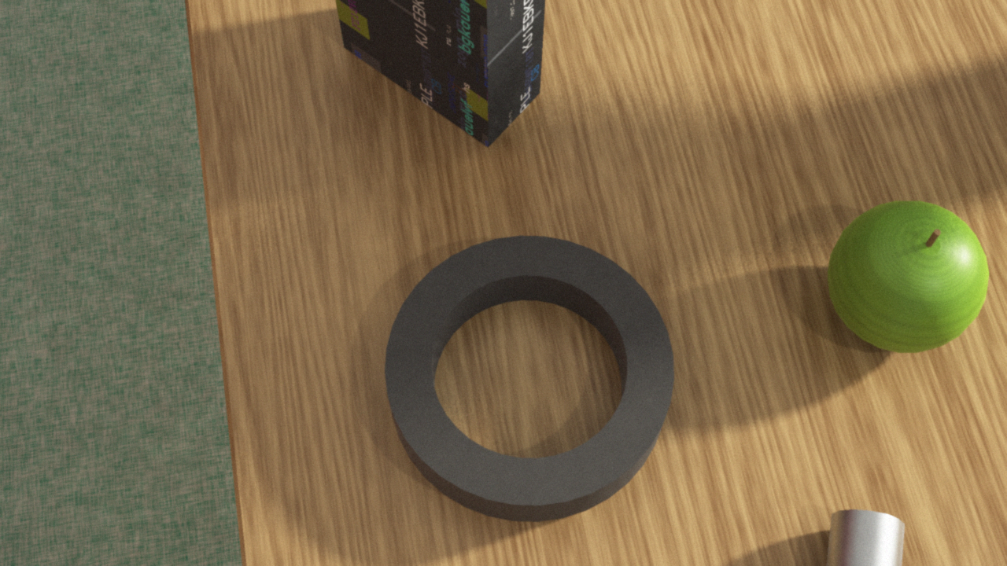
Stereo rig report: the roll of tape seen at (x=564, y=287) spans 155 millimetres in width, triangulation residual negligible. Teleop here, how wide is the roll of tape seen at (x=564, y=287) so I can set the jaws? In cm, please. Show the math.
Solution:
Actual size = 15.5 cm (given)
Answer: 15.5 cm
